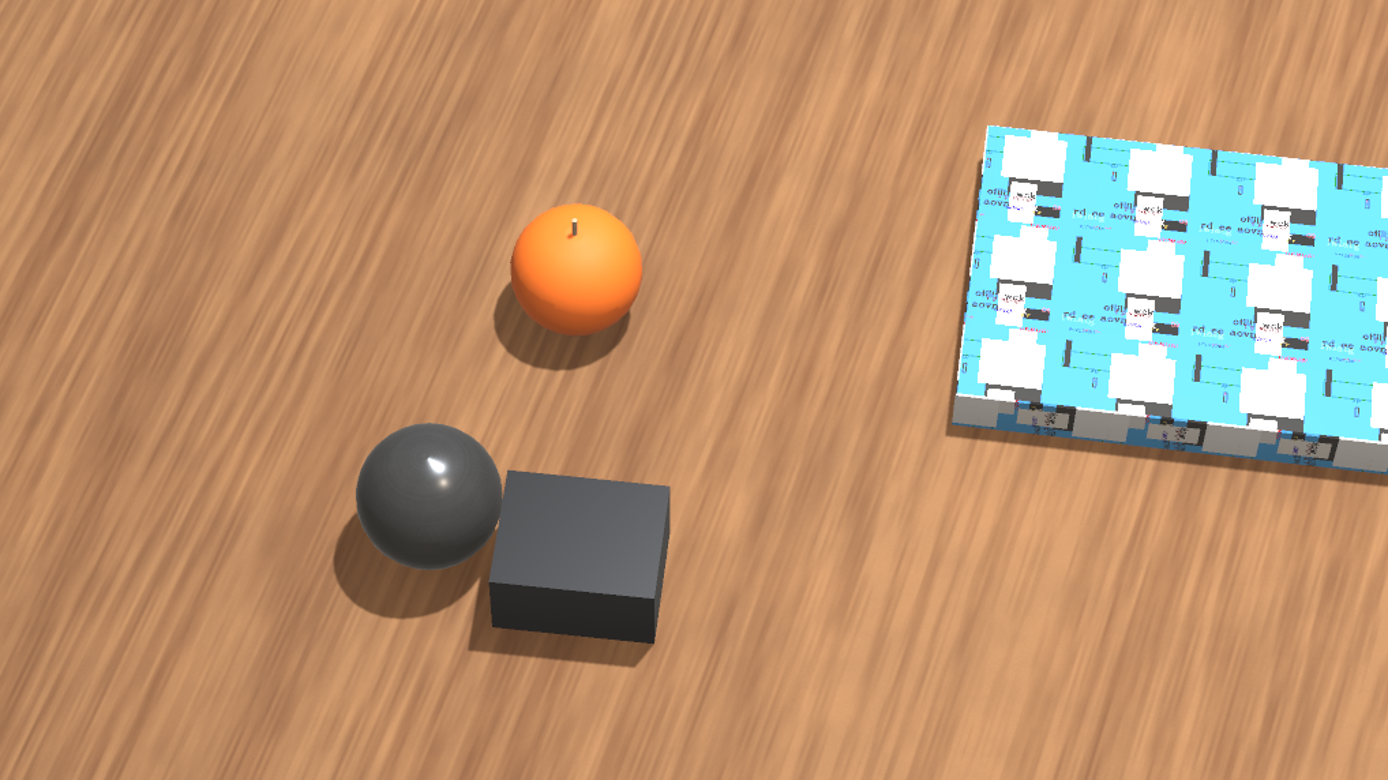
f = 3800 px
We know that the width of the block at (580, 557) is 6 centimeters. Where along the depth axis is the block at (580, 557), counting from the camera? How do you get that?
Real size = 6.0 cm (your figure)
Edges: (495, 548), (665, 565)
Size in the image = sqrt((665 - 495)^2 + (565 - 548)^2) = 171 px
Distance from the camera = focal length * real size / size in the image = 3800 * 6.0 / 171 = 133.3 cm
